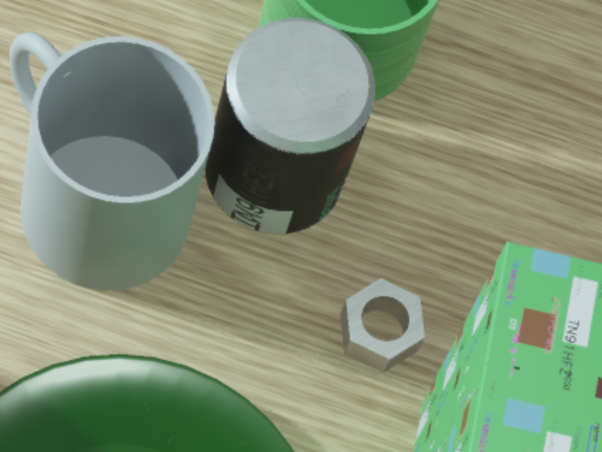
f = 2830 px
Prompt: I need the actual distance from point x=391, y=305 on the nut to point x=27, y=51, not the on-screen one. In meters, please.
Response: Roughly 0.23 meters in a straight line.

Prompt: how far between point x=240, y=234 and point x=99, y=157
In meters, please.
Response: Around 0.08 meters, point to point.

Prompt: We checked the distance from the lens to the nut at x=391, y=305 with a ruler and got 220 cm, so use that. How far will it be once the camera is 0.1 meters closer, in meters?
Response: That would be 2.1 meters.

